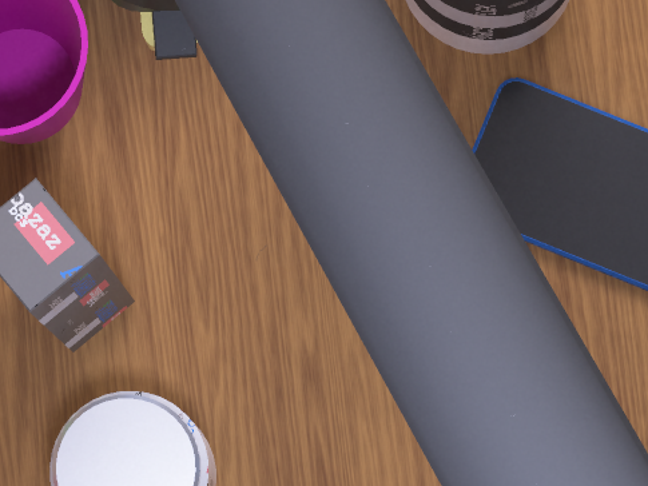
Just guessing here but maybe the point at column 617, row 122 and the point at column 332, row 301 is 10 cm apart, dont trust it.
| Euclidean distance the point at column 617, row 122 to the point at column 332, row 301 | 17 cm. |
